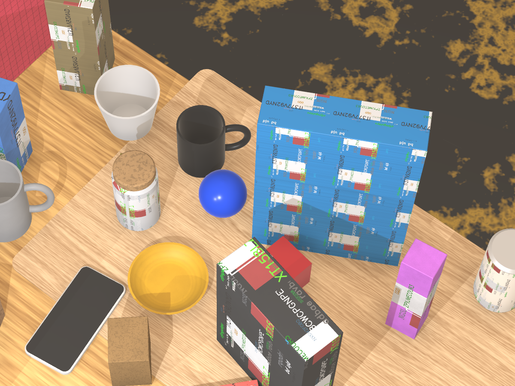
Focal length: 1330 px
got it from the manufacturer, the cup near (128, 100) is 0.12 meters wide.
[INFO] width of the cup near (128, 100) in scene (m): 0.12
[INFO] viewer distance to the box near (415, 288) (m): 2.16
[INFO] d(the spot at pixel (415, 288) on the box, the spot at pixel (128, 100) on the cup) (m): 0.7
